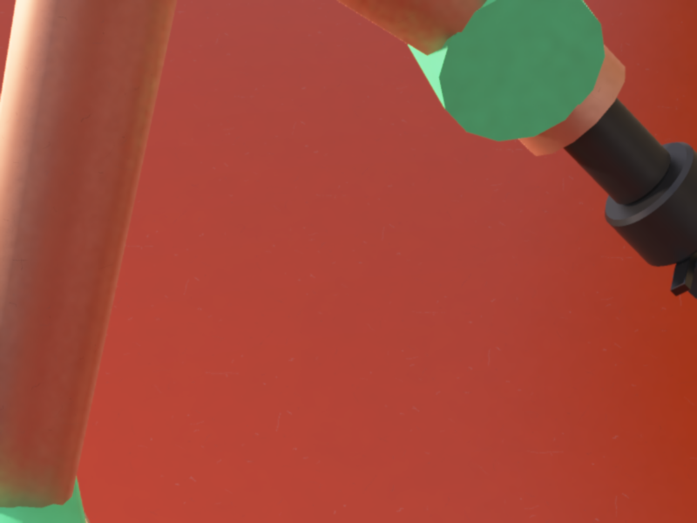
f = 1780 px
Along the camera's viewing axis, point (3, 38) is 314 cm out.
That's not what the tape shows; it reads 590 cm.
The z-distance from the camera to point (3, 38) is 590 cm.
